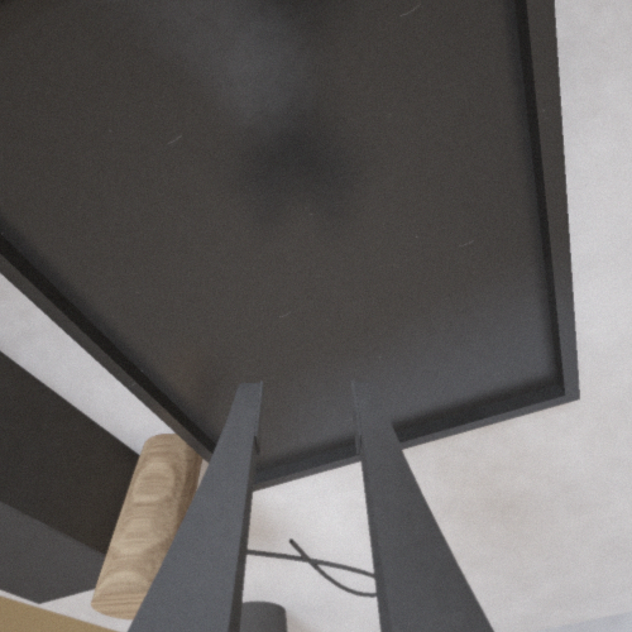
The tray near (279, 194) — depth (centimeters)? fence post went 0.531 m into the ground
15.8 cm
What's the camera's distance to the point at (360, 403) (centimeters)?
12.3 cm
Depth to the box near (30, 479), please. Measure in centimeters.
18.9 cm
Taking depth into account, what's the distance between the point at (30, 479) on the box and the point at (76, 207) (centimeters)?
12.9 cm
